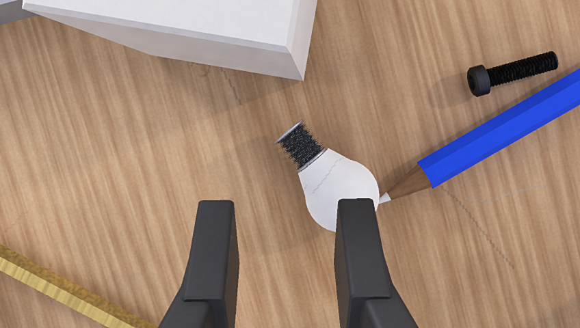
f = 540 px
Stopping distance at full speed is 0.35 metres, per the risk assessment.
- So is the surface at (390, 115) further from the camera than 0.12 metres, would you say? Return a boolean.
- True
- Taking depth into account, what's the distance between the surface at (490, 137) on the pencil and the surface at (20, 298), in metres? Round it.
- 0.16 metres
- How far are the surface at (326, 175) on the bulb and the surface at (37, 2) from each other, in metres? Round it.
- 0.09 metres
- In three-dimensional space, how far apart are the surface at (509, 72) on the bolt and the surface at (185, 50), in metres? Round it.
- 0.1 metres
